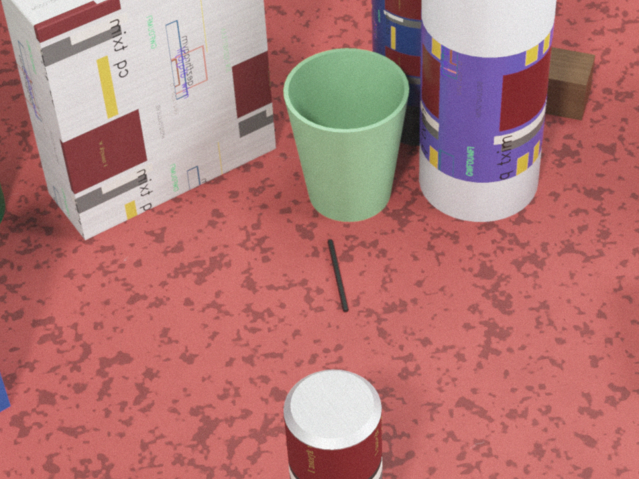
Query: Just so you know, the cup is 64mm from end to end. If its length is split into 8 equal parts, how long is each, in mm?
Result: 8
